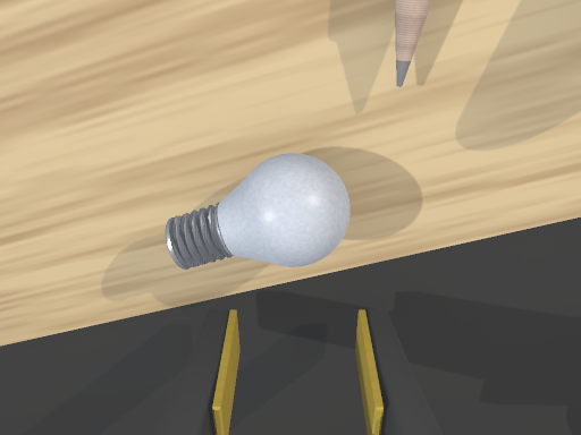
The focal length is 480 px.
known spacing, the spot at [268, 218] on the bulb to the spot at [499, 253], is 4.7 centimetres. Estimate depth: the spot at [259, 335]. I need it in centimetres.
~9.9 centimeters
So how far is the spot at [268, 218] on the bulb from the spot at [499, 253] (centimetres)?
4.7 centimeters
